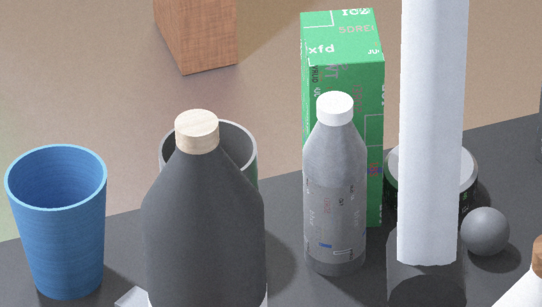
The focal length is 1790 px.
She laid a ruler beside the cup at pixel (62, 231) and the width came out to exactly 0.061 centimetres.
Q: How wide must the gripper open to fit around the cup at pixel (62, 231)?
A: Roughly 7 centimetres. The 0.061 centimetres figure must have the wrong number or unit.
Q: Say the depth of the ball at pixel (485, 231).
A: I'd say 153 centimetres.
